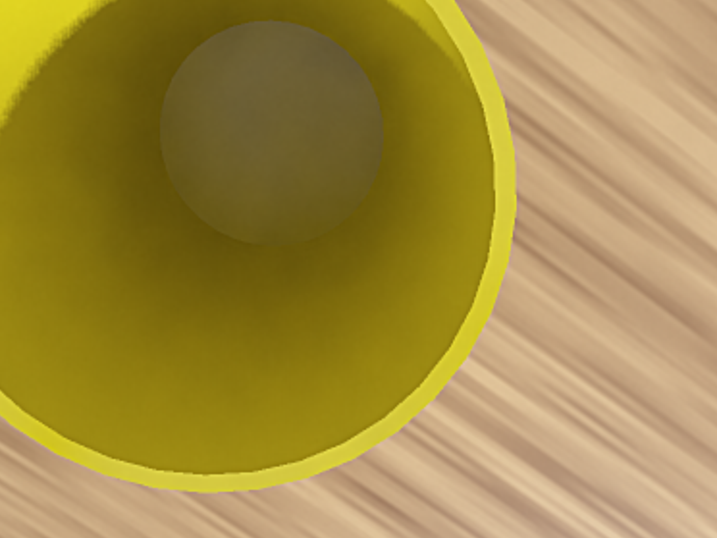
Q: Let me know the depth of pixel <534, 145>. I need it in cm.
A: 23 cm
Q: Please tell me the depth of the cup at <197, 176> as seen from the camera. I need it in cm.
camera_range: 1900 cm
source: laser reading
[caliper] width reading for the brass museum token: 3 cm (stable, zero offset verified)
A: Roughly 23 cm. The 1900 cm figure must have the wrong number or unit.
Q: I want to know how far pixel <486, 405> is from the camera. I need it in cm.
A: 25 cm
